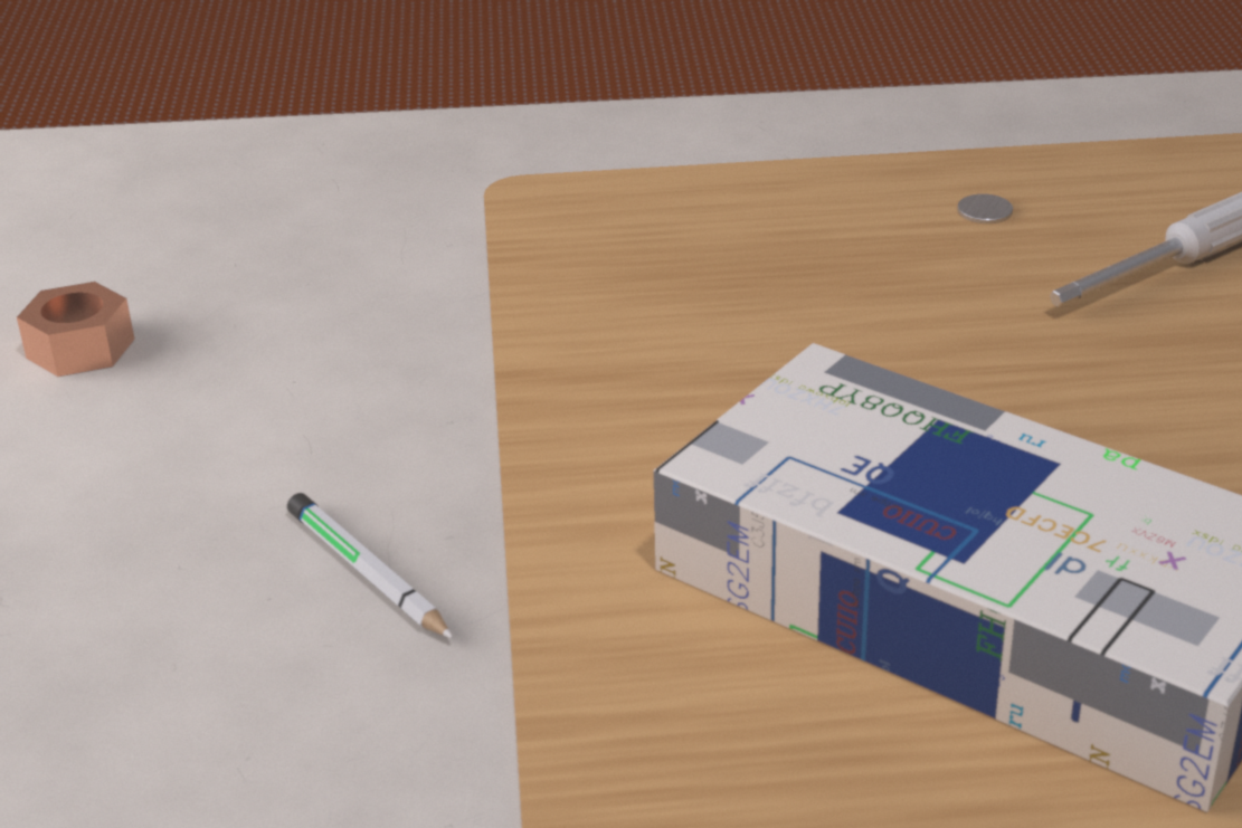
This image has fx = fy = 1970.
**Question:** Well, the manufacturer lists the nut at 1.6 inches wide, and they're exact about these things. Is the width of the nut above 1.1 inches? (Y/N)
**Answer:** Y

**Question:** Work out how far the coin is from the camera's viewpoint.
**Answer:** Approx. 33.6 inches

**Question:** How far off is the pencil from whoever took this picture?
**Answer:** Approx. 25.3 inches

